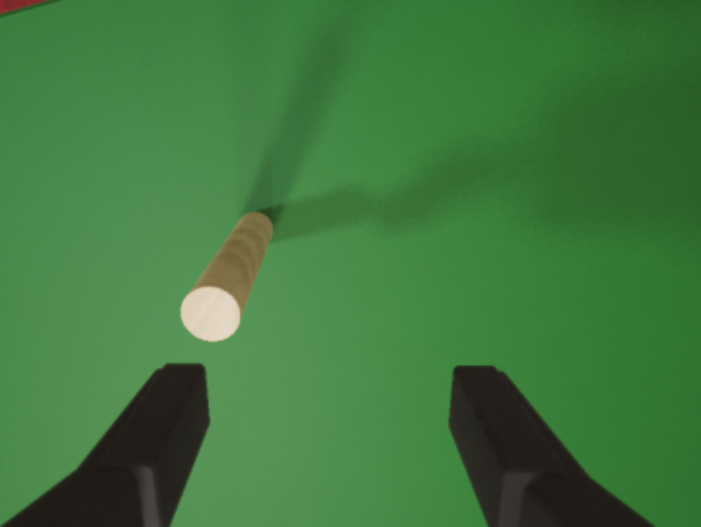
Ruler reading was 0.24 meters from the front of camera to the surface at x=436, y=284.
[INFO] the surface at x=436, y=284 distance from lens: 0.24 meters
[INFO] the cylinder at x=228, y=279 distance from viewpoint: 0.14 meters
